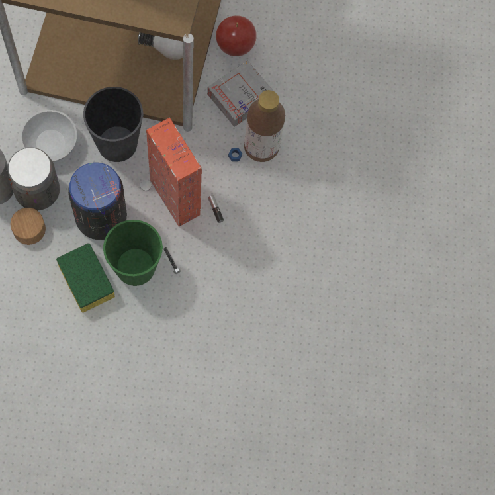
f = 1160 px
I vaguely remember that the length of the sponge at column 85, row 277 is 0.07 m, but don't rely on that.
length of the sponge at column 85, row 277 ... 0.09 m
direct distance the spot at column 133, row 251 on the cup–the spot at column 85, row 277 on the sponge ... 0.09 m
